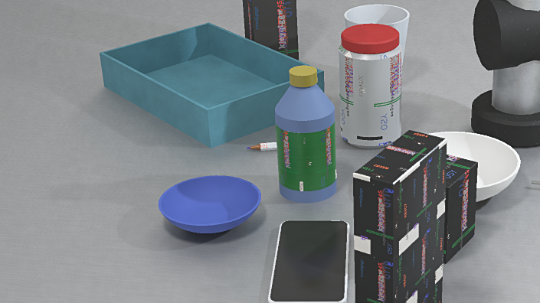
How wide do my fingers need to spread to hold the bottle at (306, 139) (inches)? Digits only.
2.5
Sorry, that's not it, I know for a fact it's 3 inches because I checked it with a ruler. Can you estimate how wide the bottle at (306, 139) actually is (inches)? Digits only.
3
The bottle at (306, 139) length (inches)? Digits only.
7.1
